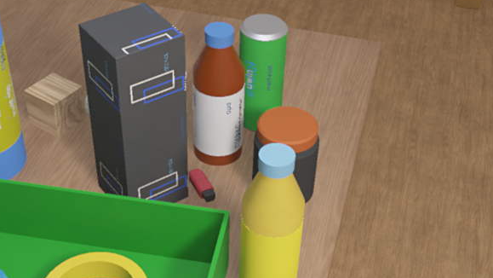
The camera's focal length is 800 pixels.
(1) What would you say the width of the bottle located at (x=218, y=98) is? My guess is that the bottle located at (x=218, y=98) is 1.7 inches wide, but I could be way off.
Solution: 2.2 inches
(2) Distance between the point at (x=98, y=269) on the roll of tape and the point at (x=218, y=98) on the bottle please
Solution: 8.7 inches
